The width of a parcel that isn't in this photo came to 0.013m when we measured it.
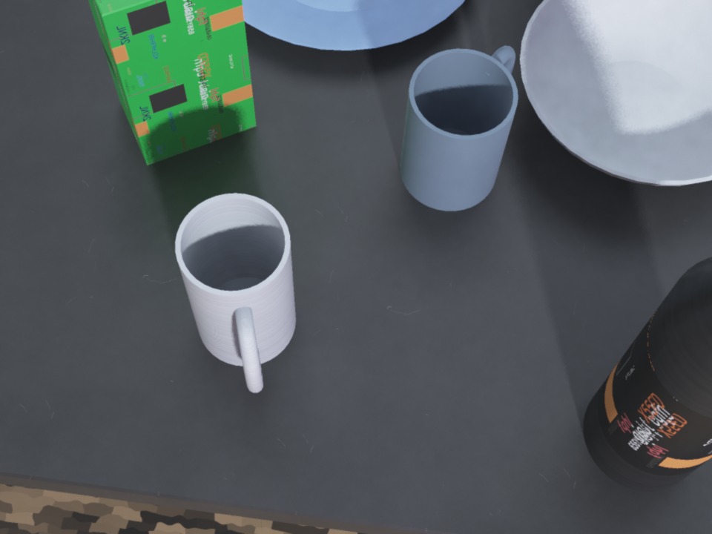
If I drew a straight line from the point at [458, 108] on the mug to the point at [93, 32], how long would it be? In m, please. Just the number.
0.289
